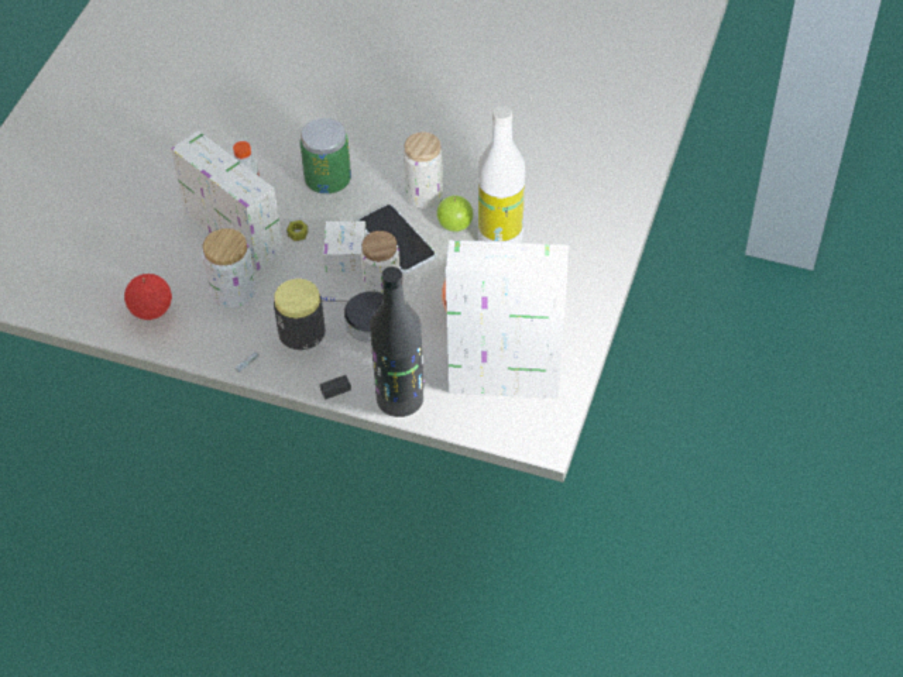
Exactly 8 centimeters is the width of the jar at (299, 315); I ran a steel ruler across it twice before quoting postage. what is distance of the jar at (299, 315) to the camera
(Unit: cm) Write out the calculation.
Physical size = 8.0 cm (from the question)
Edges: (275, 317), (322, 311)
Apparent size = √((322 − 275)² + (317 − 311)²) = 47 px
Focal length ≈ 1610 px
Distance = focal length × physical size / apparent size = 1610 × 8.0 / 47 = 274.0 cm
